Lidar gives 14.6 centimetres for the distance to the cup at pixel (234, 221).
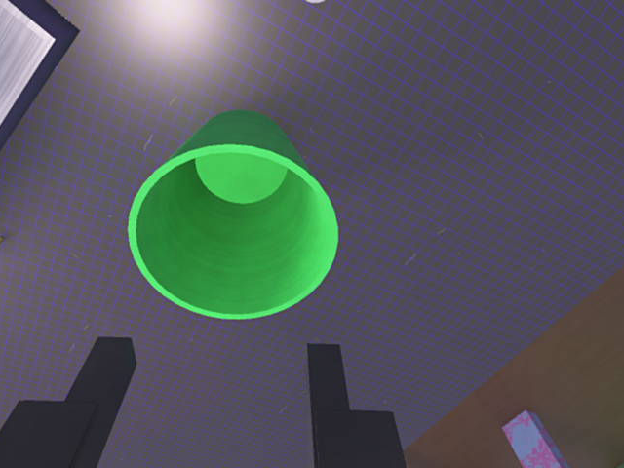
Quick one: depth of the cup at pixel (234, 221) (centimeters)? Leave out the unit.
14.6
